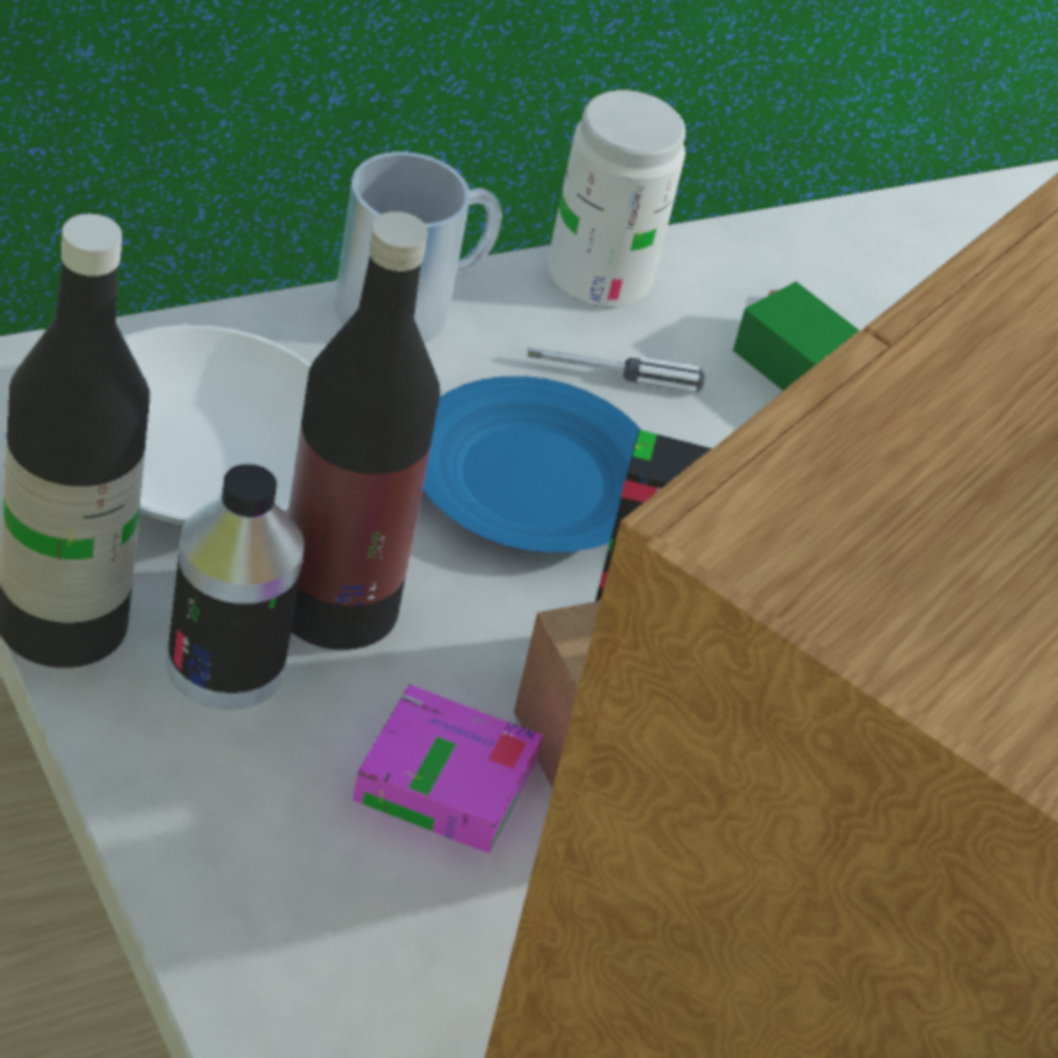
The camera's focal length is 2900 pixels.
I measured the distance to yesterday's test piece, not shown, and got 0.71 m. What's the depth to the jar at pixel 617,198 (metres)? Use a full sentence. The camera sees the jar at pixel 617,198 at a depth of 1.98 m.
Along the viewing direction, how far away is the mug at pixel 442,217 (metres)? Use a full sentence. Measured from the camera, the mug at pixel 442,217 is 1.98 m away.
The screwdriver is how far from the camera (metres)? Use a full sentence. The camera is separated from the screwdriver by 1.99 m.
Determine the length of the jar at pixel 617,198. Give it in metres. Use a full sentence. The longest visible dimension of the jar at pixel 617,198 is 0.15 m.
